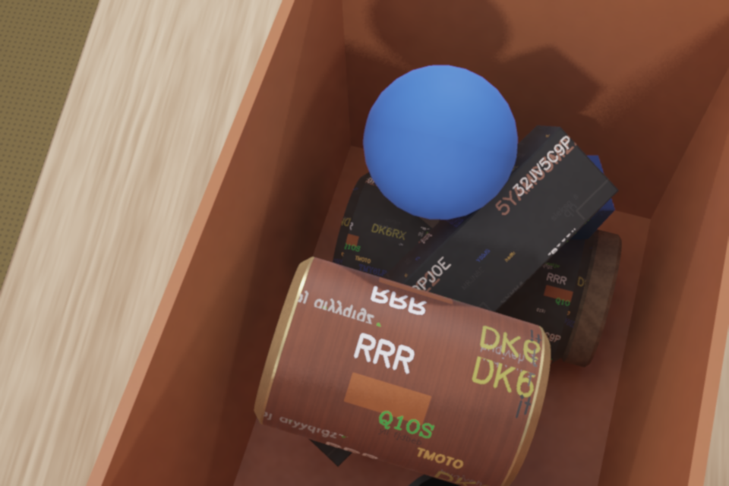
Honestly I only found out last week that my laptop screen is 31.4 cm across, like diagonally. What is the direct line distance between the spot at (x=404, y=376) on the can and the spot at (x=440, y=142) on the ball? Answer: 9.5 cm
